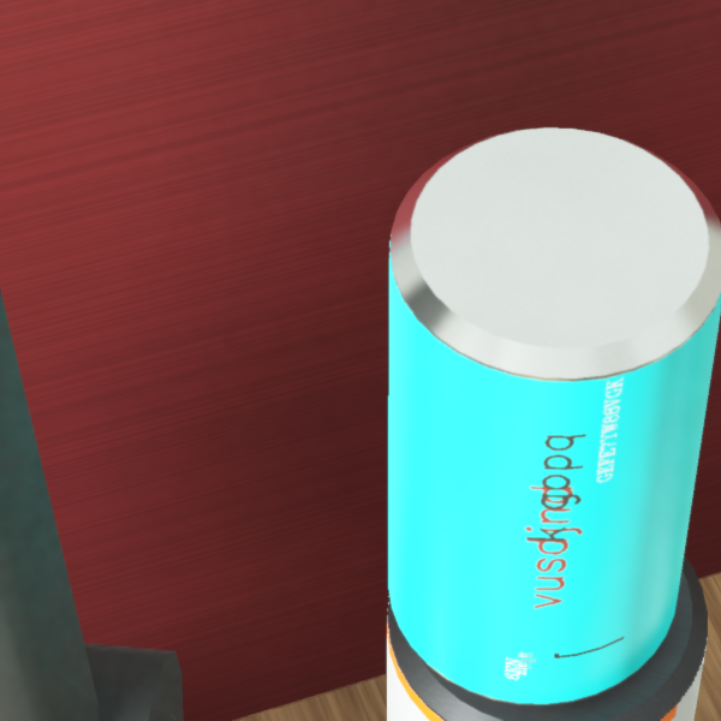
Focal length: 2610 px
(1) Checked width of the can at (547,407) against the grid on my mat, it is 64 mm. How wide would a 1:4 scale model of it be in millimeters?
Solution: 16 mm
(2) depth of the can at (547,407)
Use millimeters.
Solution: ~496 mm
